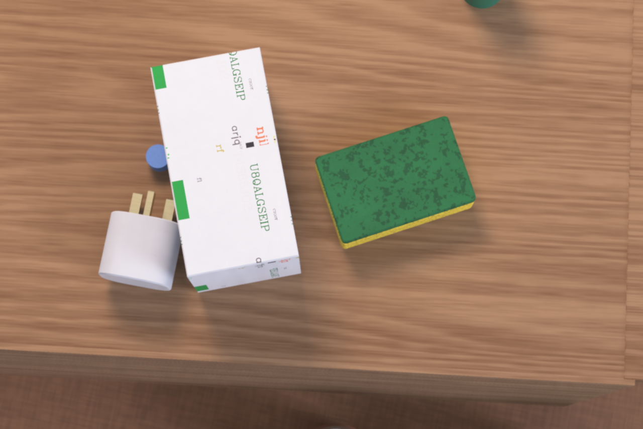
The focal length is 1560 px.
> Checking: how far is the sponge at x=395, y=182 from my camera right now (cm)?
~99 cm
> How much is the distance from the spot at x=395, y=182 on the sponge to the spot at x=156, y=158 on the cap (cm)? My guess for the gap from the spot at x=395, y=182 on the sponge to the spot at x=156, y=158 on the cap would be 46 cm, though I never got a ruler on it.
~16 cm
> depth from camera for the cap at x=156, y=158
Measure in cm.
~101 cm
